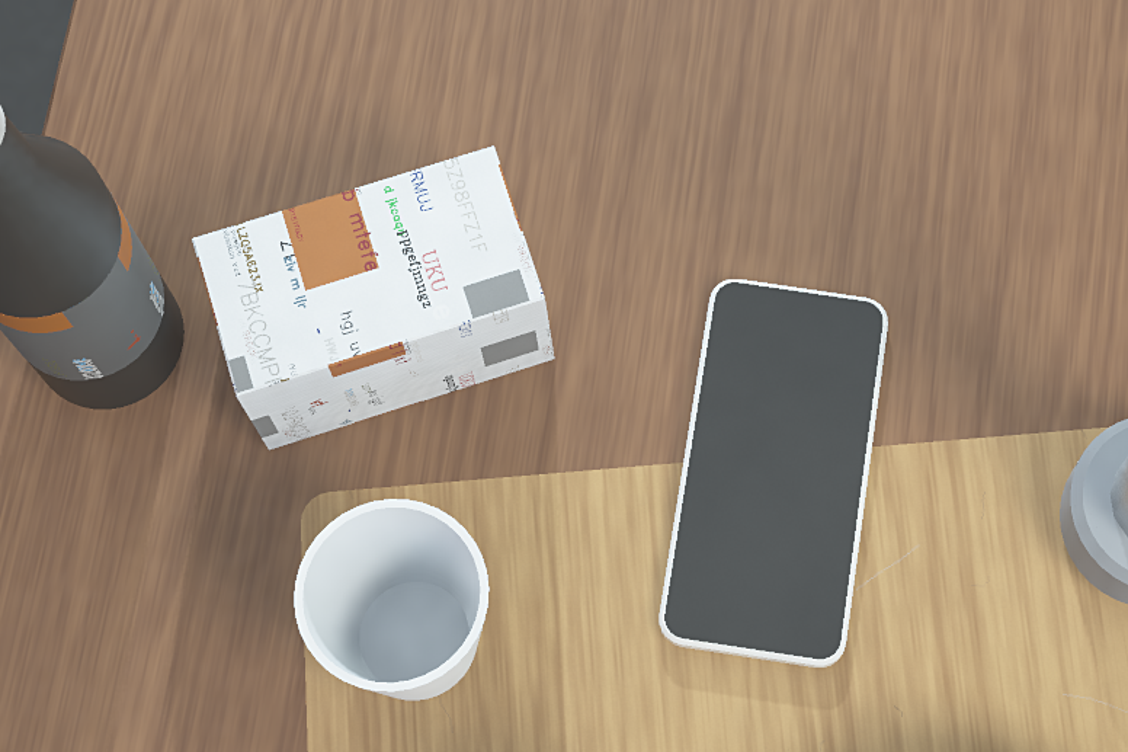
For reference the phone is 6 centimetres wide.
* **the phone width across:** 6 centimetres
